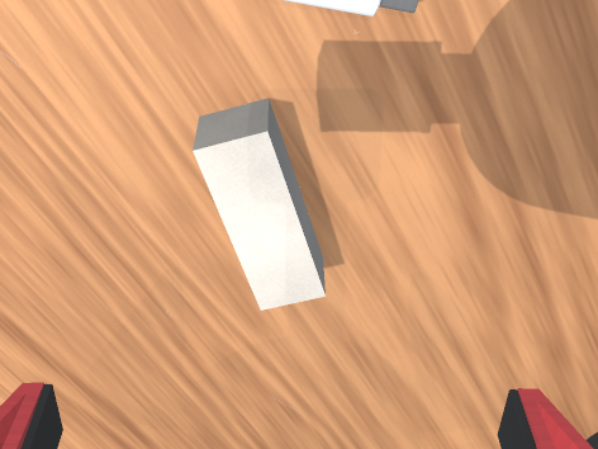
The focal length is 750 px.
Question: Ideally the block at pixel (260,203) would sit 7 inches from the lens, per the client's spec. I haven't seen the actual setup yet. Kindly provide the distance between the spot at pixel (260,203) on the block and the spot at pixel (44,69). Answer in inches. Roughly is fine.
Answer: 3 inches

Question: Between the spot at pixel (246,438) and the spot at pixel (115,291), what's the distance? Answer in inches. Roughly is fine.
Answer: 4 inches

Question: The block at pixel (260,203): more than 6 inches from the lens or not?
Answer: yes

